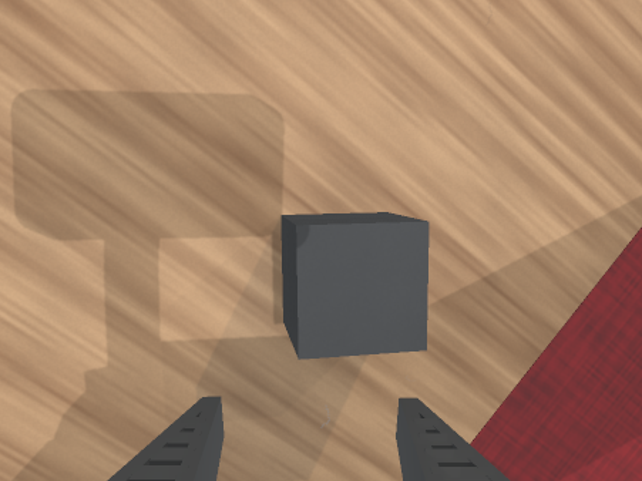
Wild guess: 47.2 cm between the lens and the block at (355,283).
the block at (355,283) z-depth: 12.6 cm.
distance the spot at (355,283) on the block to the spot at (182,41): 8.3 cm.
